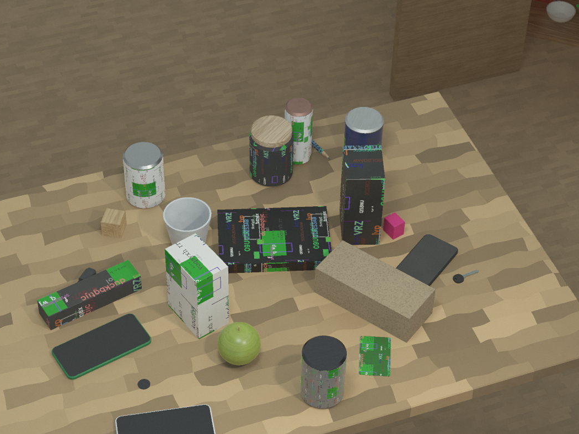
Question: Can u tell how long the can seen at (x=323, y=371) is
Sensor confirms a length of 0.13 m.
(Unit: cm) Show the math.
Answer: Actual span = 13.0 cm, as given
So the length is 13.0 cm.
